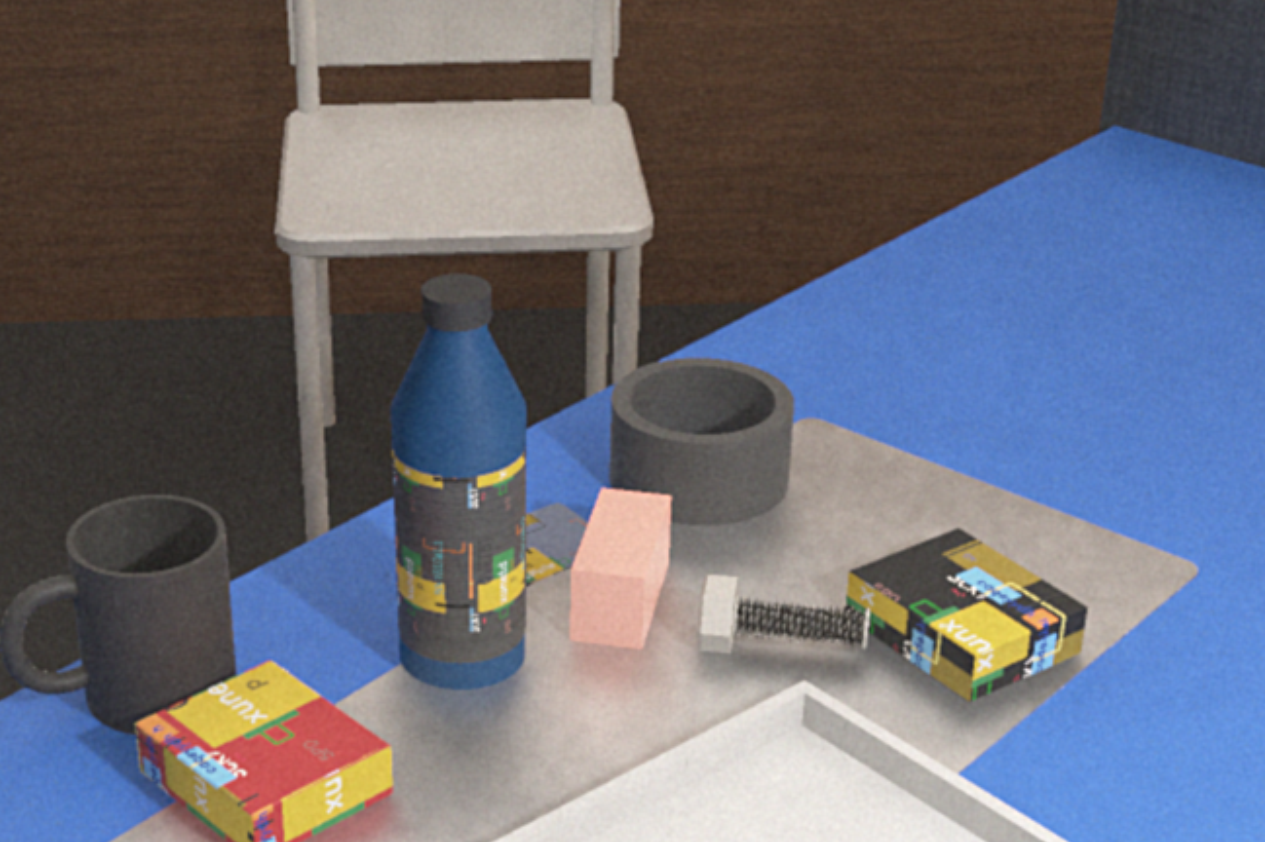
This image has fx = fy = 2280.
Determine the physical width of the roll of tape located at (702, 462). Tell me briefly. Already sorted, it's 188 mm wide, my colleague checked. The width across the roll of tape located at (702, 462) works out to 188 mm.
